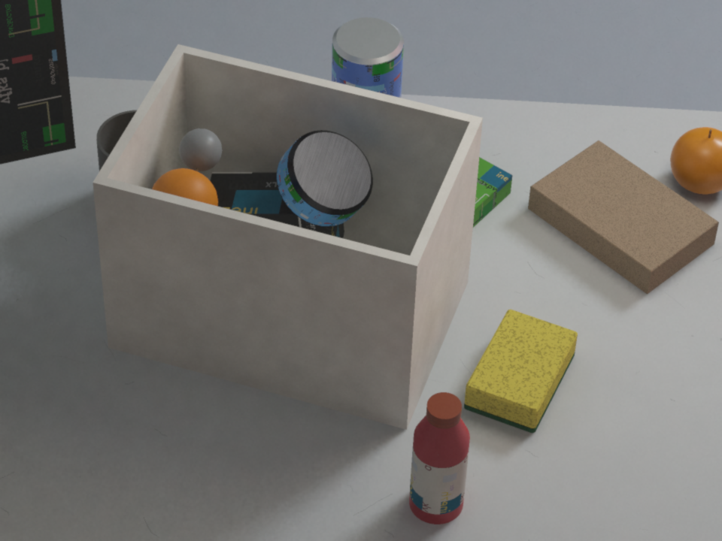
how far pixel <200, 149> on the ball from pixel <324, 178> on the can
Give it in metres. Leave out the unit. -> 0.12
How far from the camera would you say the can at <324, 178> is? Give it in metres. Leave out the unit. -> 1.9
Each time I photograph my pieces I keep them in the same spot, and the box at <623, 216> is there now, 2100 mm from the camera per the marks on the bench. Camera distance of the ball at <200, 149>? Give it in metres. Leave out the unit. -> 1.93
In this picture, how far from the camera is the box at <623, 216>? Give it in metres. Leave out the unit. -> 2.1
